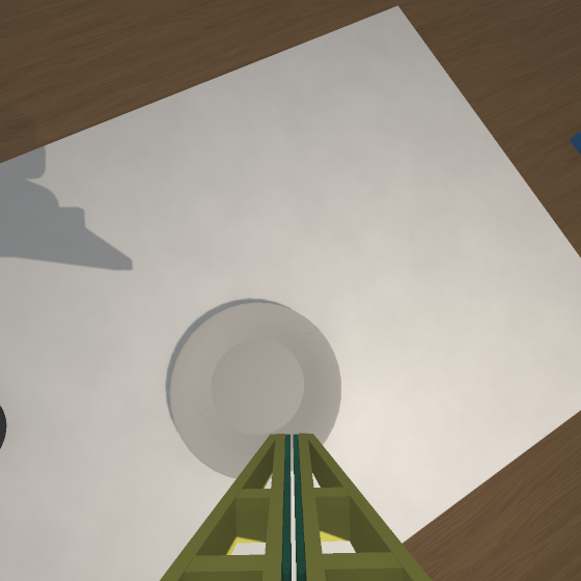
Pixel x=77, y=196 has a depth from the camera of 40 centimetres.
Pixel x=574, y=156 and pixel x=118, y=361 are 193 centimetres apart.
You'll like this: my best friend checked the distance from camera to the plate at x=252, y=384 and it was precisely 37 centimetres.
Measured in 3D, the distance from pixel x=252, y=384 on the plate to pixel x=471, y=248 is 35 centimetres.
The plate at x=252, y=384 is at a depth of 37 centimetres.
